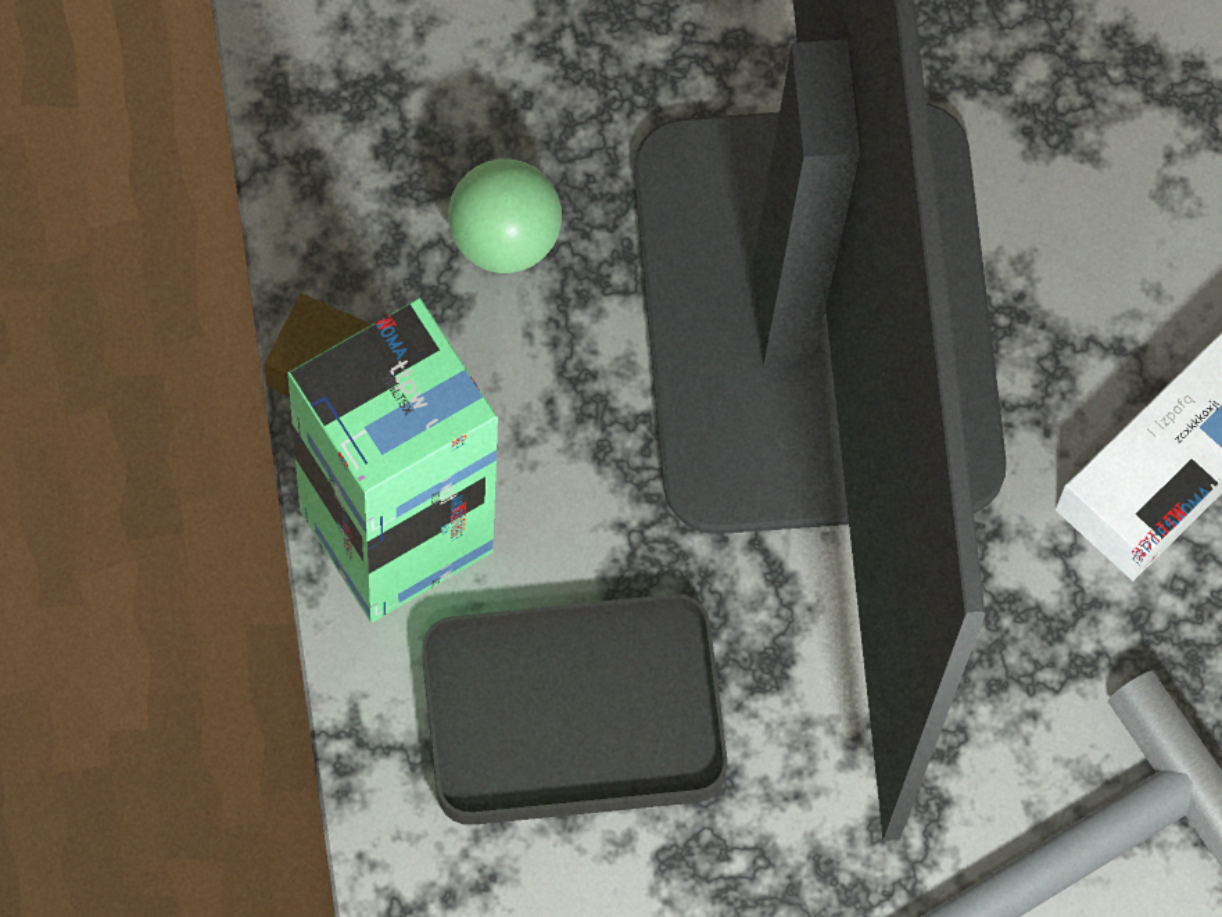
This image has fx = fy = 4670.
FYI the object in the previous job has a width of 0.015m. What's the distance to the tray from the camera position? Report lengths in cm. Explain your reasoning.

Actual size ≈ 14.2 cm
Edge pixels: (428, 724), (718, 695)
Size in pixels = √((718 − 428)² + (724 − 695)²) = 291 px
Distance from the camera = focal length × actual size ÷ size in pixels = 4670 × 14.2 ÷ 291 = 227.9 cm
